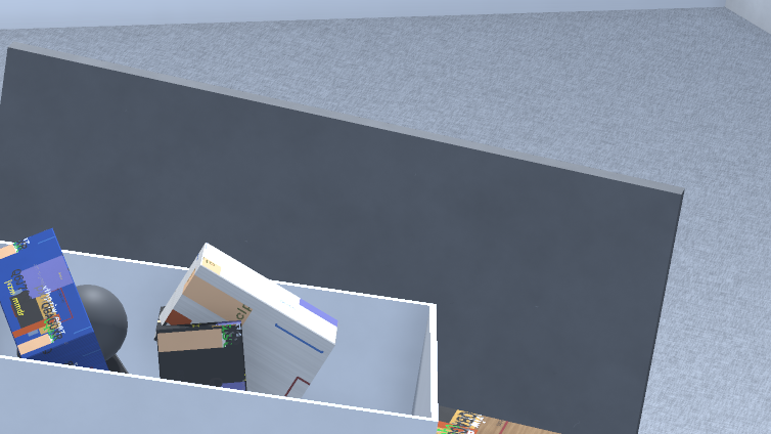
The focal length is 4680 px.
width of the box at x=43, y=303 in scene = 0.06 meters
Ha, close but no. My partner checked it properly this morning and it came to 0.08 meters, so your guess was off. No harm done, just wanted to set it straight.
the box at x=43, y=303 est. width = 0.08 meters
